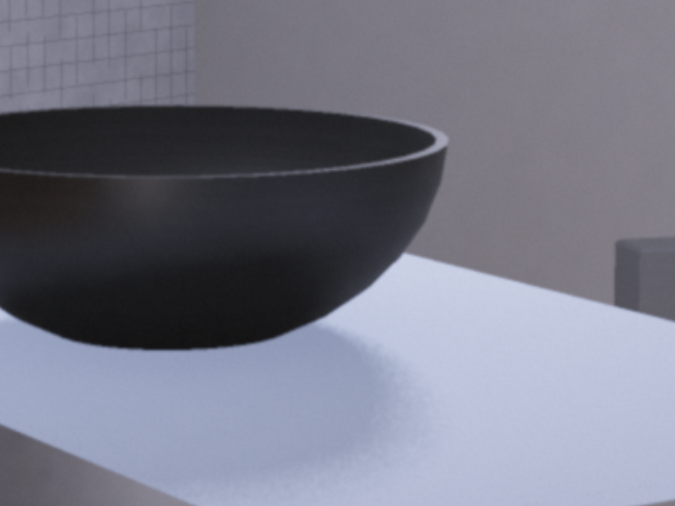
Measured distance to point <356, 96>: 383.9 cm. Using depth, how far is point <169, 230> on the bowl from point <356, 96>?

approx. 322.7 cm

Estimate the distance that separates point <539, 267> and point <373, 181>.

approx. 307.9 cm

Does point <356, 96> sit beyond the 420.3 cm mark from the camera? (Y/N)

N

